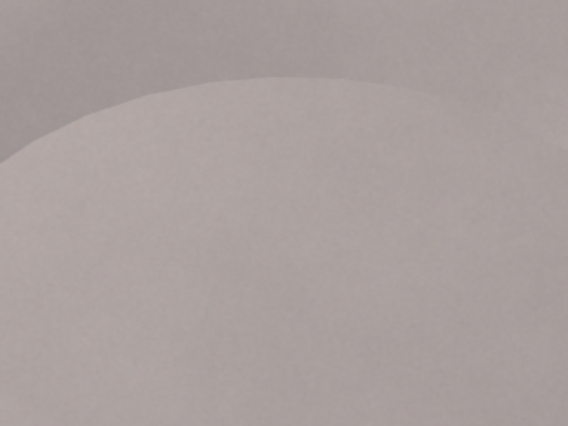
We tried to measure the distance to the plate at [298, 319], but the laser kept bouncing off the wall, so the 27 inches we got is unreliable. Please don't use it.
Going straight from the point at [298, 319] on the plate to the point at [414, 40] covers 3 inches.
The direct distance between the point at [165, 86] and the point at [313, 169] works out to 1.4 inches.
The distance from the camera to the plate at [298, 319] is 22.6 inches.
